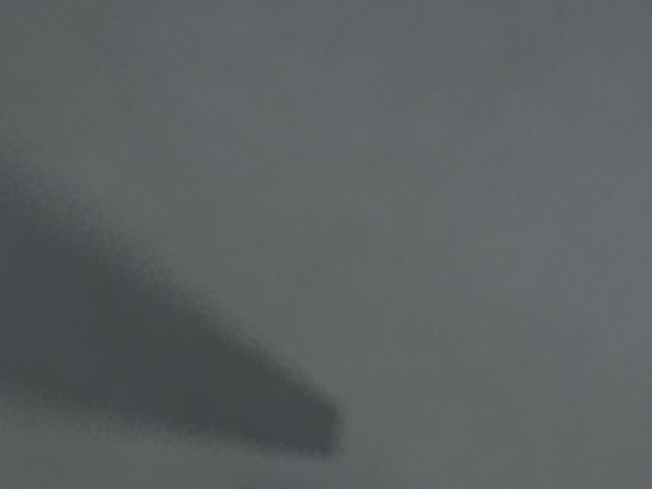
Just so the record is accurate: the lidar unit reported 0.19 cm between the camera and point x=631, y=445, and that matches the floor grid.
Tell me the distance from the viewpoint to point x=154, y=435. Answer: roughly 15 cm
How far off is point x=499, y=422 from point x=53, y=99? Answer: roughly 9 cm
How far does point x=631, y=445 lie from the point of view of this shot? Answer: About 15 cm, going by the photo. Is 0.19 cm a typo?
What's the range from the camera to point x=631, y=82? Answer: roughly 14 cm
